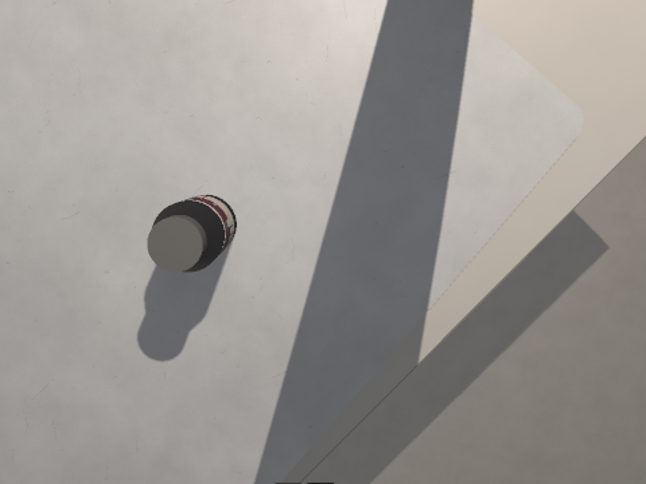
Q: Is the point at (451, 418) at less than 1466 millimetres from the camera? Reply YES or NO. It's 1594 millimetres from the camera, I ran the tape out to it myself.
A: NO
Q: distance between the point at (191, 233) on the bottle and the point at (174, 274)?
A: 133 millimetres
